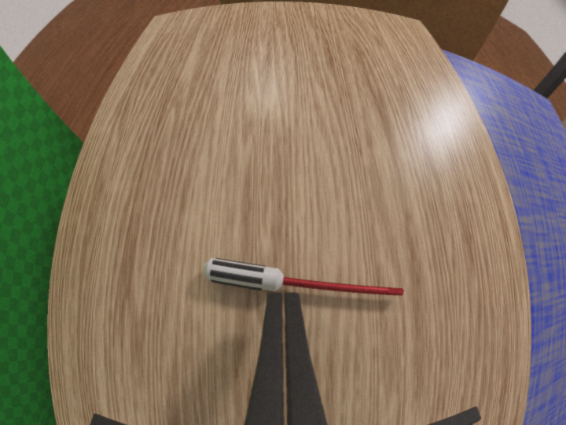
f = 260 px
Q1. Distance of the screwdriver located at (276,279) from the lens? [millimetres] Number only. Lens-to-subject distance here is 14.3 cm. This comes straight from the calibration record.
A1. 143

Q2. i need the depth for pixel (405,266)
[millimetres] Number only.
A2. 160

